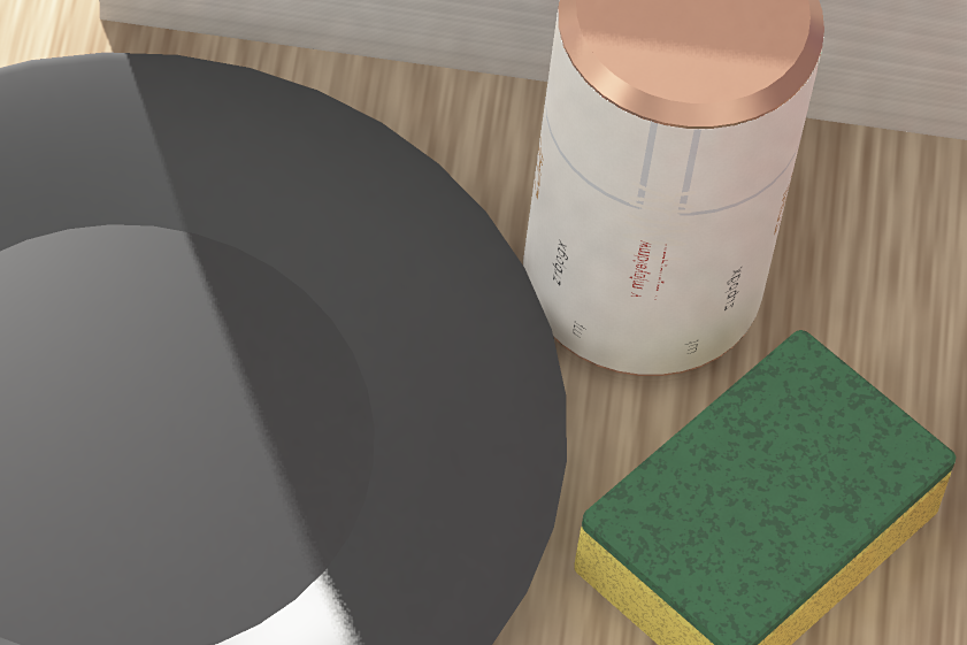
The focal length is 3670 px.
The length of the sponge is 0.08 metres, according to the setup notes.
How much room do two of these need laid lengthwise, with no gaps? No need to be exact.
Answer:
0.16 metres.
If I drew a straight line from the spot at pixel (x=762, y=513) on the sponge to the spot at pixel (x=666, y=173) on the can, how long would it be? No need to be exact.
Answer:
Around 0.08 metres.
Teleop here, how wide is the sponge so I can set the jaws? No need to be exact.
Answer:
Around 0.05 metres.
